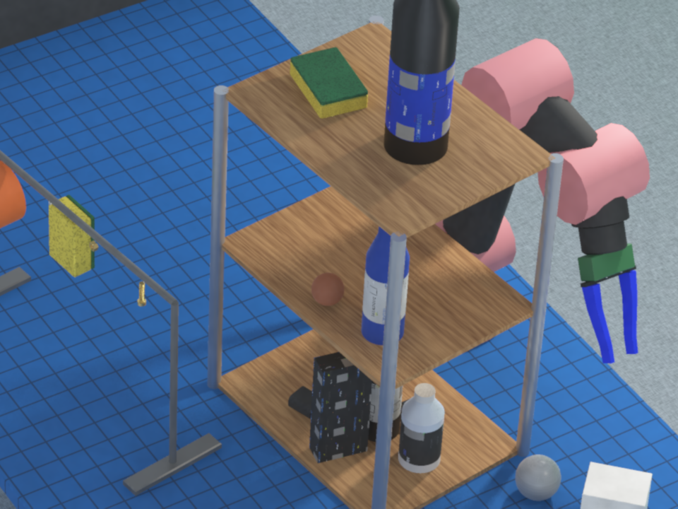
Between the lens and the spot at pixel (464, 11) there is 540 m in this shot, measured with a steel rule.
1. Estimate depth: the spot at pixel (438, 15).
4.13 m
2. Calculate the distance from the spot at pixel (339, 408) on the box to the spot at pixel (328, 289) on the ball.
0.21 m
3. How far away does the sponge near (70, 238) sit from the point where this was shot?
4.56 m
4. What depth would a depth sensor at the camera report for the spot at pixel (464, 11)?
I think there's been a mix-up: it looks like 6.8 m, not 540 m.
